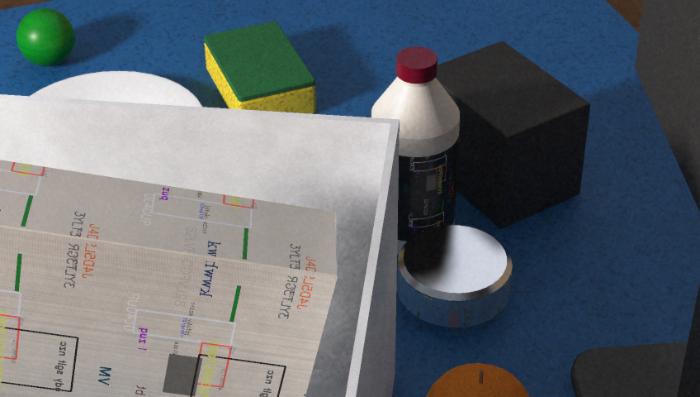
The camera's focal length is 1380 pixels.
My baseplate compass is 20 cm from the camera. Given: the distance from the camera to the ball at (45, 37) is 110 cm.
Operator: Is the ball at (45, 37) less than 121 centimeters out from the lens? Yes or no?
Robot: Yes
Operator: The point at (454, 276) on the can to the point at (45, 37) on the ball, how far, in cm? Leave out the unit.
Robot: 41.8
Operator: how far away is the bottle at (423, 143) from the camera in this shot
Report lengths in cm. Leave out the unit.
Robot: 88.3
